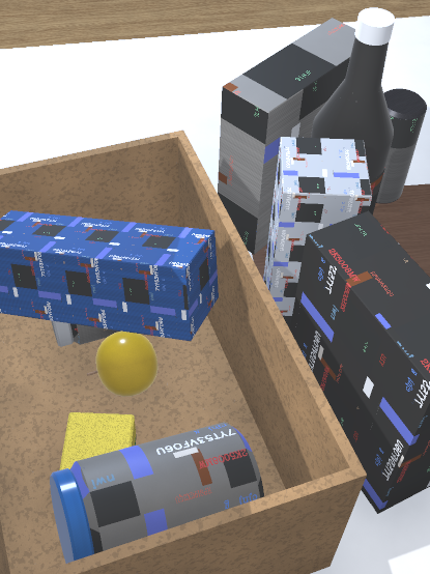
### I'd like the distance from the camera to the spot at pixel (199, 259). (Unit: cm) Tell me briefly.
Looks like 60.5 cm.

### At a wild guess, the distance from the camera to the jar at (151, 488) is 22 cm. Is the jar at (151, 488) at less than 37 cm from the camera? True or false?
false

